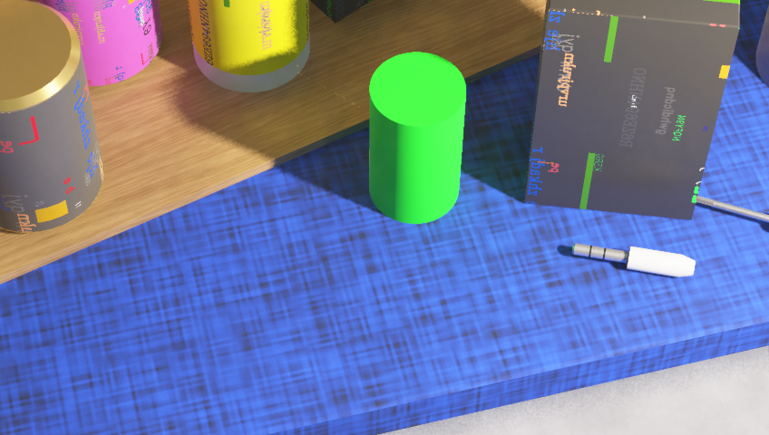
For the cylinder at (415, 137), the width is 48 mm.
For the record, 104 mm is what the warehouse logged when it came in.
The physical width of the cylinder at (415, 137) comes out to 104 mm.
